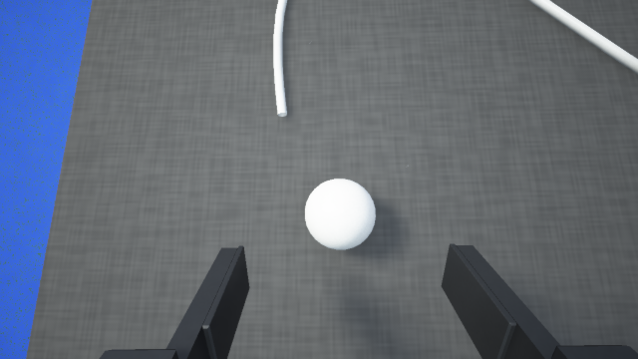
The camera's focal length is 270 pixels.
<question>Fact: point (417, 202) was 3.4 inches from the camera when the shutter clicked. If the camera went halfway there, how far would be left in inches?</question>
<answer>1.7</answer>
